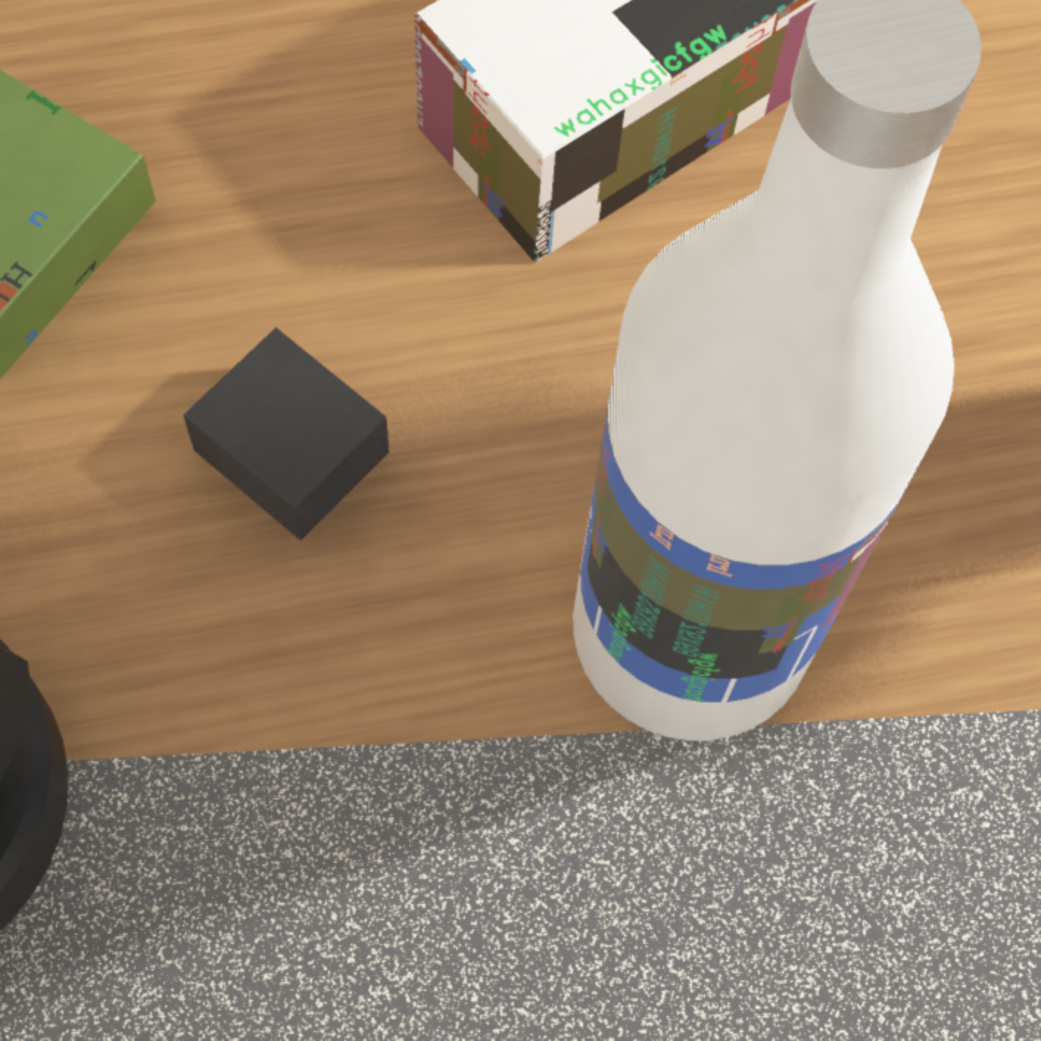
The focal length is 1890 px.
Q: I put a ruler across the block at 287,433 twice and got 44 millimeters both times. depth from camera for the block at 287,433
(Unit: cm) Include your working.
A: Actual span = 4.4 cm (given)
Opposite edges: (224, 377), (353, 487)
Apparent span = √((353 − 224)² + (487 − 377)²) = 170 px
Distance = focal length × actual span / apparent span = 1890 × 4.4 / 170 = 48.9 cm
